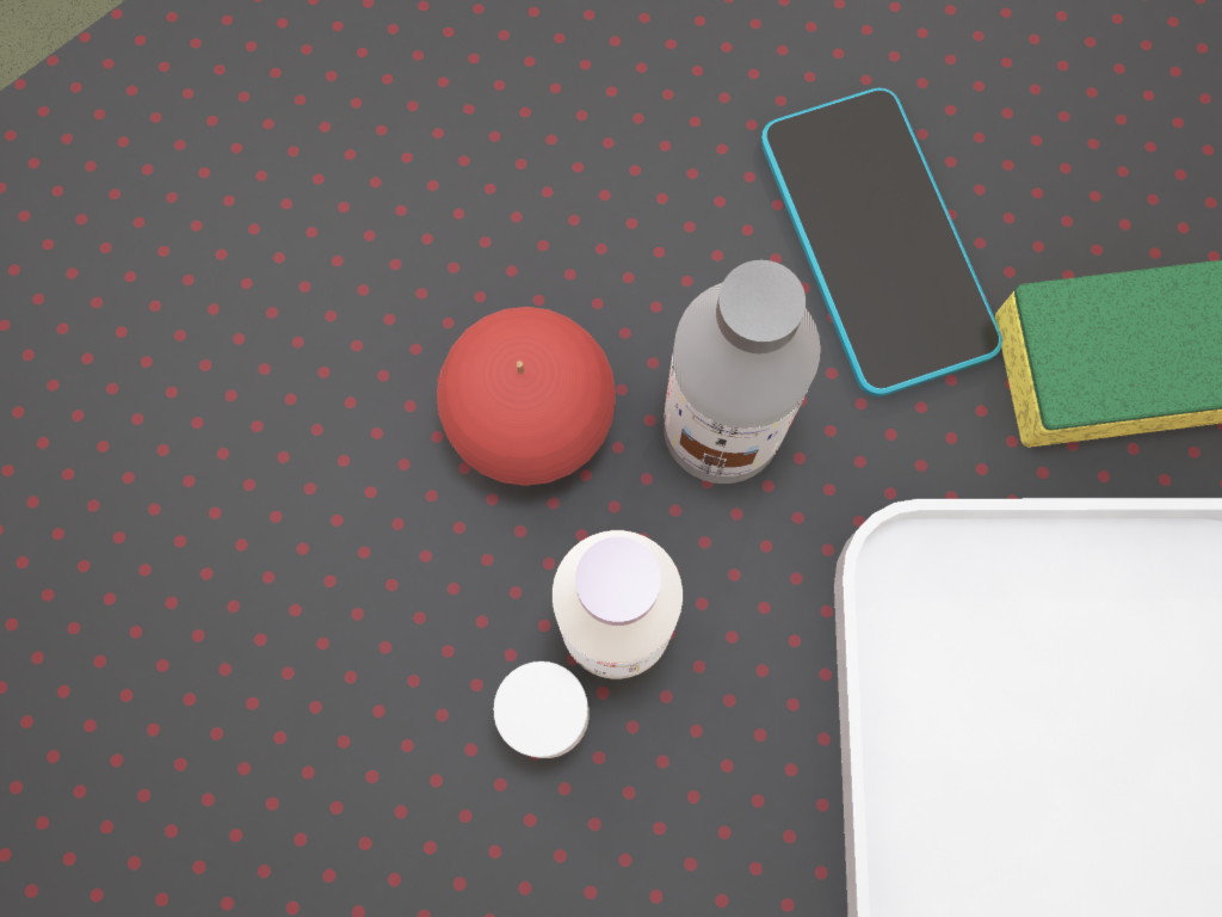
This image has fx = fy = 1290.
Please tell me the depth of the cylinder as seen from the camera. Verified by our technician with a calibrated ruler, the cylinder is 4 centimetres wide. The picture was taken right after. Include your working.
Real size = 4.0 cm (from the question)
Opposite edges: (494, 709), (587, 709)
Apparent size = 587 - 494 = 93 px
Distance from the camera = focal length * real size / apparent size = 1290 * 4.0 / 93 = 55.5 cm
